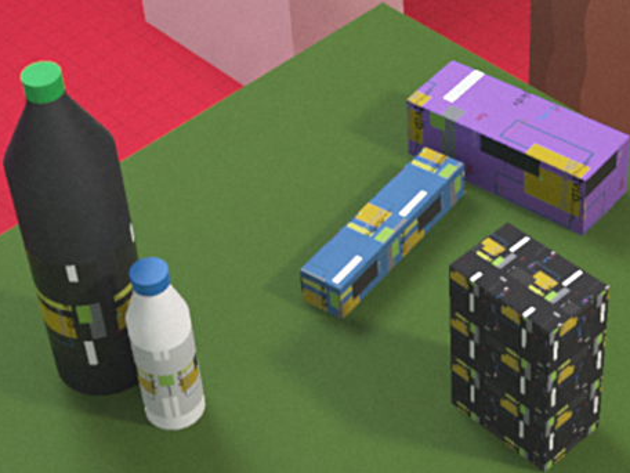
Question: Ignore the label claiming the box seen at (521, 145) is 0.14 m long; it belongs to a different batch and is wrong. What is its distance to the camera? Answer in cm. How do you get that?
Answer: Physical size ≈ 21.4 cm
Edge pixels: (412, 94), (622, 193)
Apparent size = sqrt((622 - 412)^2 + (193 - 94)^2) = 232 px
Focal length ≈ 1620 px
Distance from the camera = focal length * physical size / apparent size = 1620 * 21.4 / 232 = 149.4 cm
